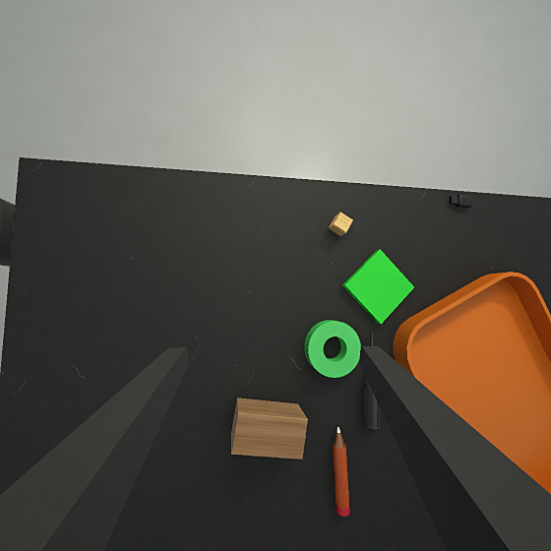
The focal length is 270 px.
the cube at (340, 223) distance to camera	36.4cm
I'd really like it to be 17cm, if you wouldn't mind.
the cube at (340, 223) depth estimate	36.4cm
